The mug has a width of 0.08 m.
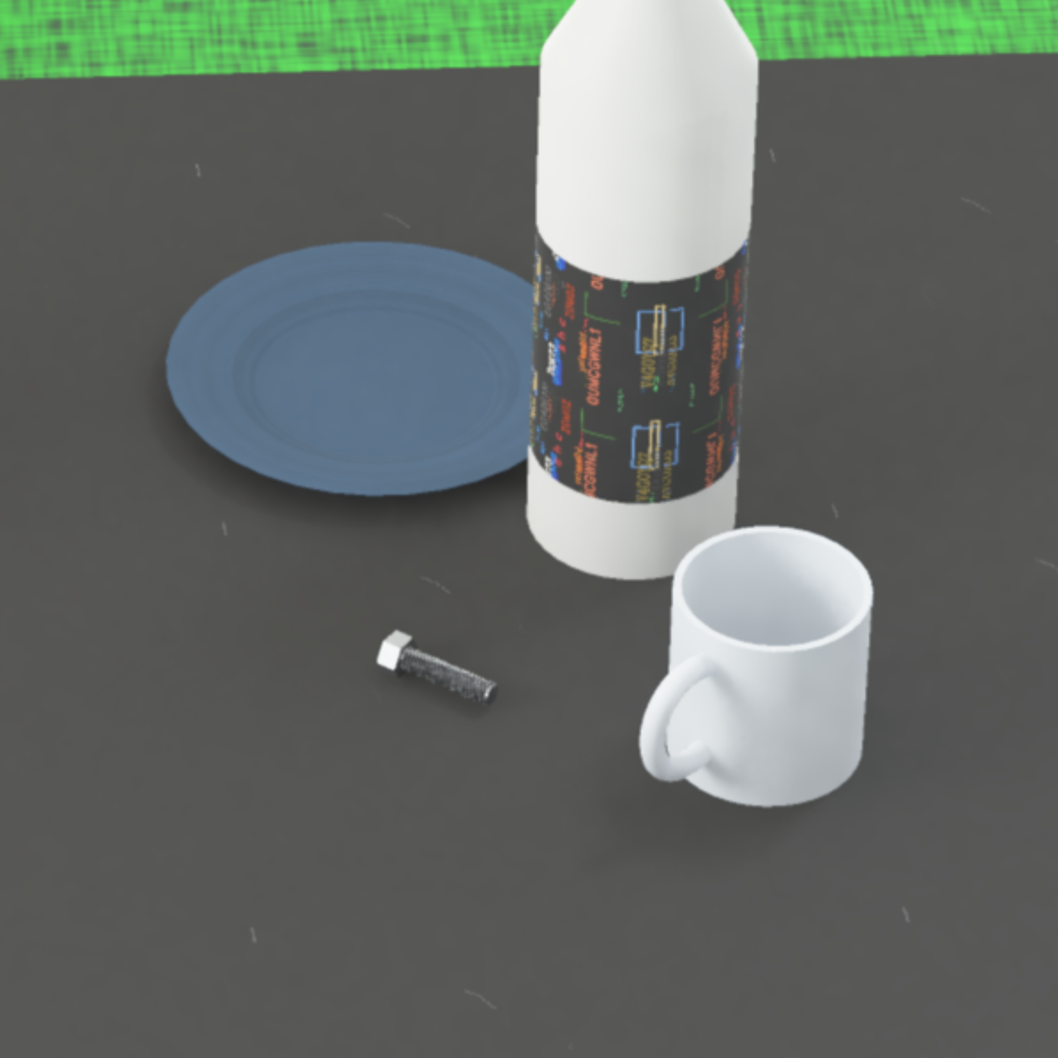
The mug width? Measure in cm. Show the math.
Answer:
True size = 8.0 cm, as given
Answer: 8.0 cm
